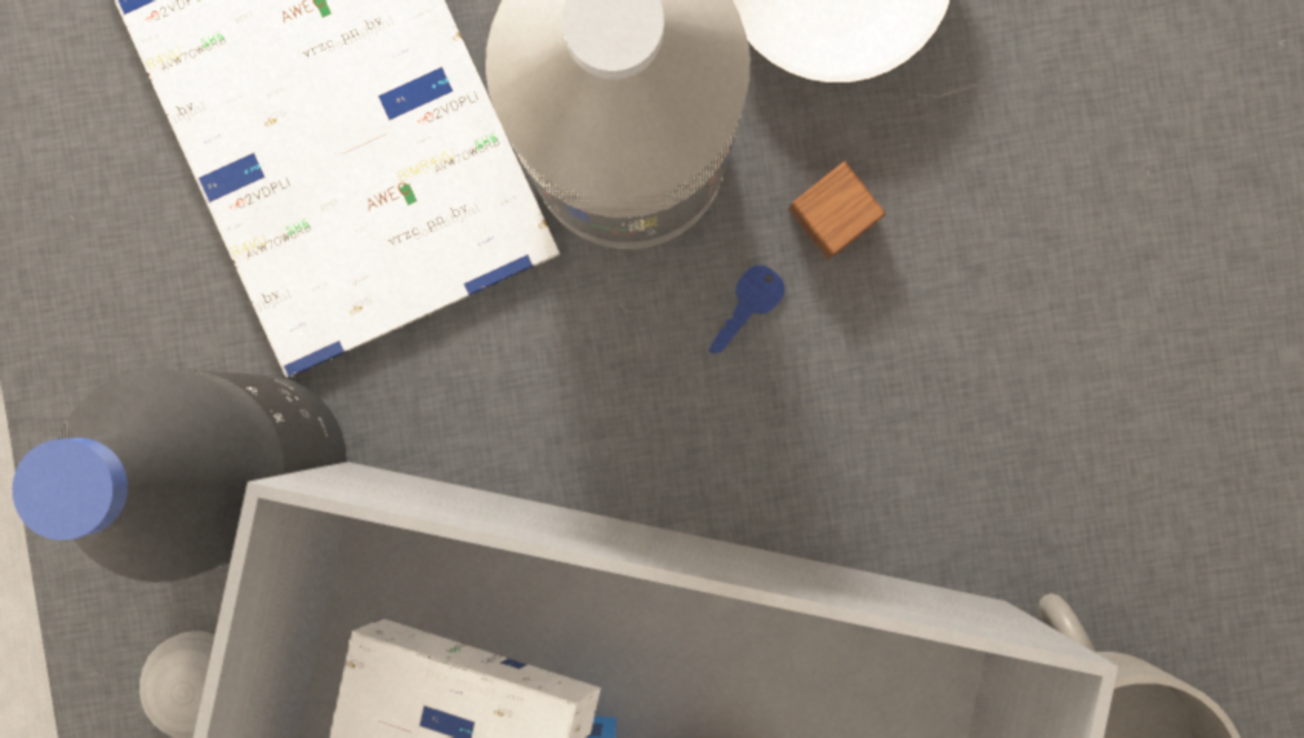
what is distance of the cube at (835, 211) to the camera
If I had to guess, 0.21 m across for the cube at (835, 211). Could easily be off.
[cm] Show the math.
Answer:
Physical size ≈ 3.2 cm
Opposite edges: (807, 234), (865, 187)
Apparent size = √((865 - 807)² + (234 - 187)²) = 75 px
Focal length ≈ 2010 px
Distance = focal length × physical size / apparent size = 2010 × 3.2 / 75 = 85.8 cm
